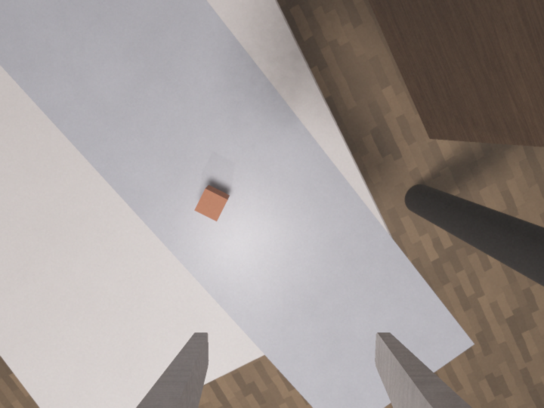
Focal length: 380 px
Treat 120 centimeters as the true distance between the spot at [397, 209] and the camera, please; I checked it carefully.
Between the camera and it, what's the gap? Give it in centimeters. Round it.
120 centimeters.

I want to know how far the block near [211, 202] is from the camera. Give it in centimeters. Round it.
43 centimeters.

